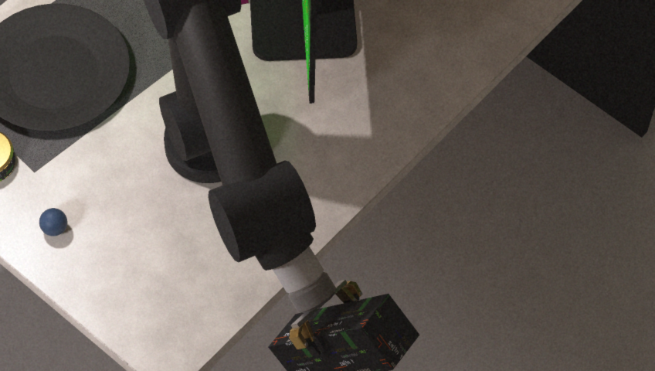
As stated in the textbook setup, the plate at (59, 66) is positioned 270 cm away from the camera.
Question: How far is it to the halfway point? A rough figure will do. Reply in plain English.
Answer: Going by the figure you gave, it's 135 cm.

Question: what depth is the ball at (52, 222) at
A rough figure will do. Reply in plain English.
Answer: Depth: 253 cm.

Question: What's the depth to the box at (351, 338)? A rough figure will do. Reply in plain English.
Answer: The depth is 225 cm.

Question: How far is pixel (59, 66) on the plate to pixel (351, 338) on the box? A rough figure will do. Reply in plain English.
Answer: It comes to 71 cm.

